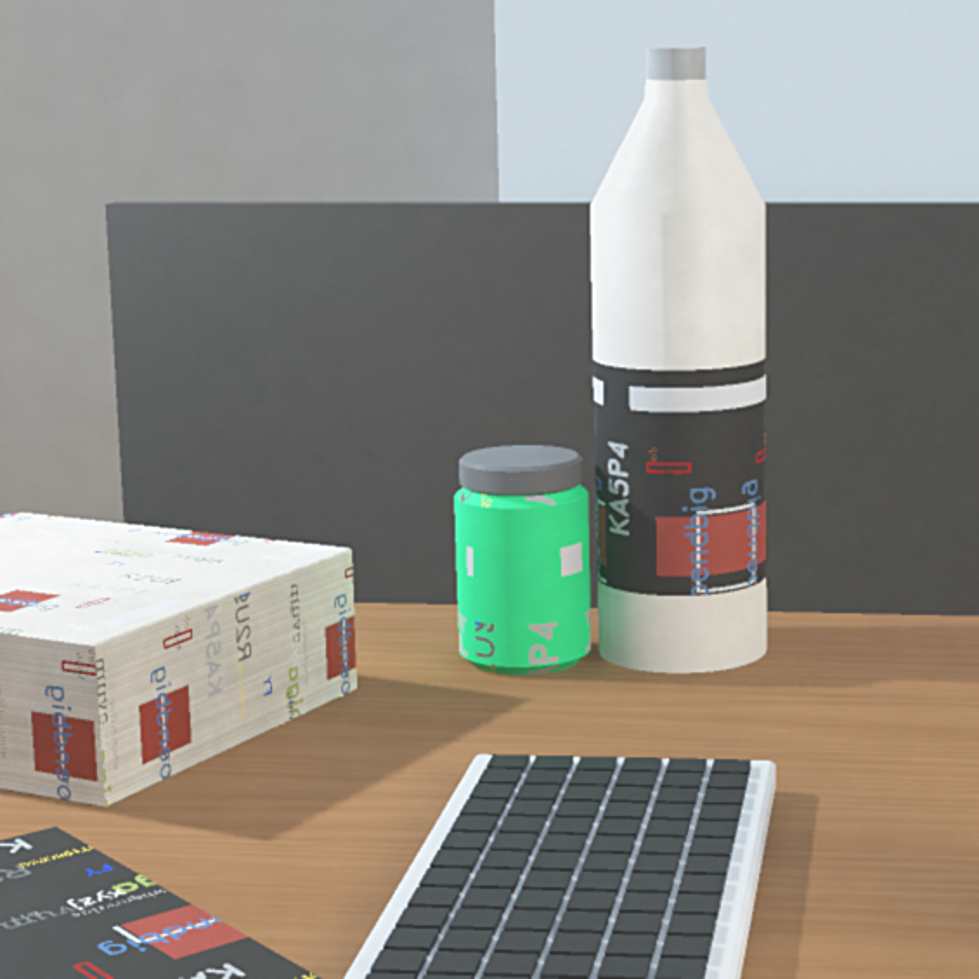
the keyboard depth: 84.2 cm
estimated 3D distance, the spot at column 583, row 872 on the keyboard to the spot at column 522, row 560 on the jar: 31.6 cm
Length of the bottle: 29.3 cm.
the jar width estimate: 6.2 cm
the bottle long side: 29.3 cm
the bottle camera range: 106.1 cm
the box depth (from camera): 93 cm
